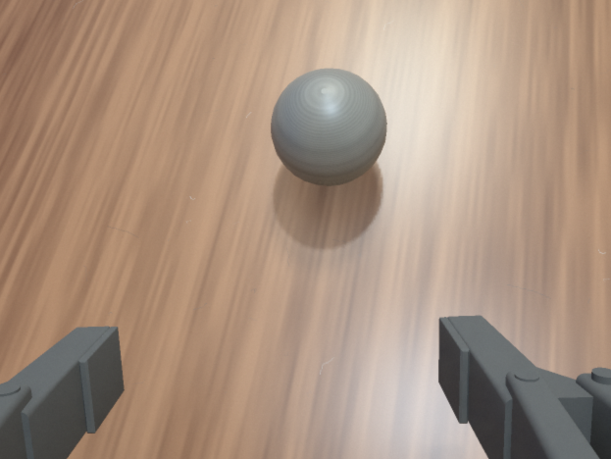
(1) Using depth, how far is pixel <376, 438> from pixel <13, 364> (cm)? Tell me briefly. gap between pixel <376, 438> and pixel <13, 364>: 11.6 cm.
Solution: Using the given value, 11.6 cm.
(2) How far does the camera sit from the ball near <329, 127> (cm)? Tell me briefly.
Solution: 16.4 cm.
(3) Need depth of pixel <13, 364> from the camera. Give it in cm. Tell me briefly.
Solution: It's 18 cm away.
